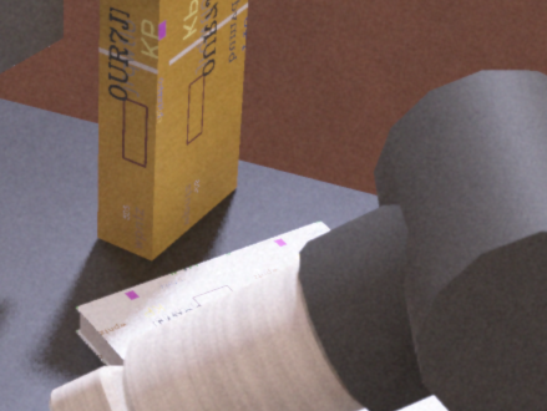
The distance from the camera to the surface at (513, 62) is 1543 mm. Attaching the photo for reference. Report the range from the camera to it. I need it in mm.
1543 mm.
